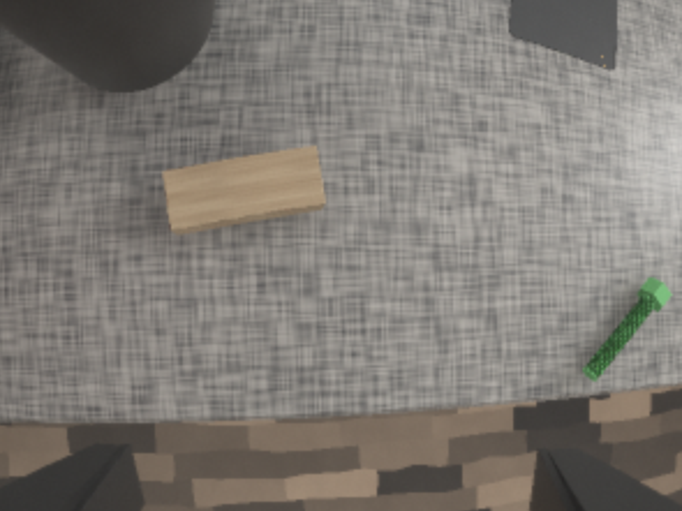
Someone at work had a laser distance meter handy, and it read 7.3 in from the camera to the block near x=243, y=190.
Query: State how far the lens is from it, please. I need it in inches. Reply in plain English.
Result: It's 7.3 in, as stated.
